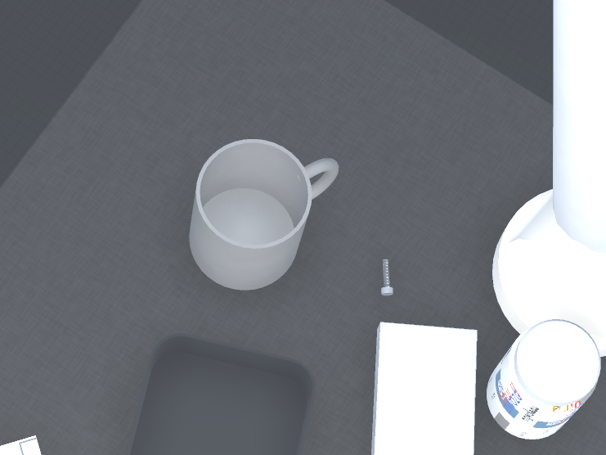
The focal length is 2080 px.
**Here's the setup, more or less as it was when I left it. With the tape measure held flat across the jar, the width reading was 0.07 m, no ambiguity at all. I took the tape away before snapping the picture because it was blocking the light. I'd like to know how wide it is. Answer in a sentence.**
Measured across, the jar comes to 0.07 m.

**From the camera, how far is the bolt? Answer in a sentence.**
In camera coordinates, the bolt has a depth of 1.73 m.

